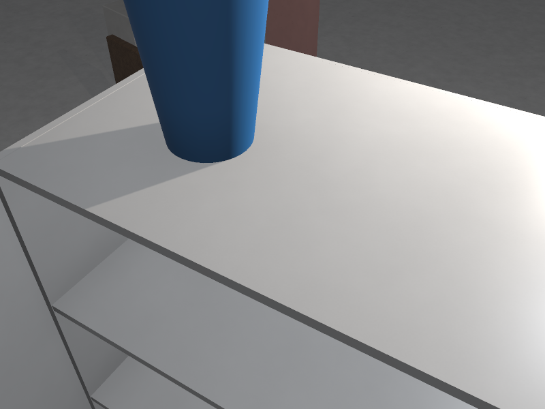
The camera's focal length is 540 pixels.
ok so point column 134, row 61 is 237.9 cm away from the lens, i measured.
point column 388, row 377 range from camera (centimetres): 42.8
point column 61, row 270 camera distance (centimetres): 47.8
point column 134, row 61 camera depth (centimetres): 237.9
